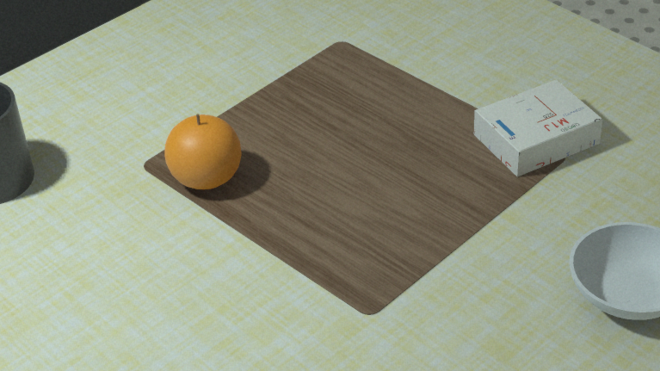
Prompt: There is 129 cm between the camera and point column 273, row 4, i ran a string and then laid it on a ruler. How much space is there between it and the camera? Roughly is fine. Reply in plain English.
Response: The depth is 129 cm.

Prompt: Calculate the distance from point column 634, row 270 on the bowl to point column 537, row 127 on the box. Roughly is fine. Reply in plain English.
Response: It comes to 16 cm.

